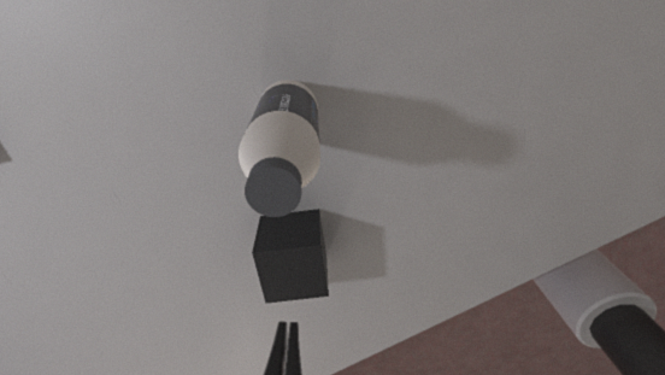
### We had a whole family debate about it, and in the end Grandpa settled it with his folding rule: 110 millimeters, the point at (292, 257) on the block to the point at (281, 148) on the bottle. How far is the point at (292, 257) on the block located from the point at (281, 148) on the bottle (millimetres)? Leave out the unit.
110

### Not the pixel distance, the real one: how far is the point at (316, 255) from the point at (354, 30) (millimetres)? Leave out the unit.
141

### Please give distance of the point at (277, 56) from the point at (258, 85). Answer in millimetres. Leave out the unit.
22

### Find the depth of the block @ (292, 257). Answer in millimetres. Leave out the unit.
247

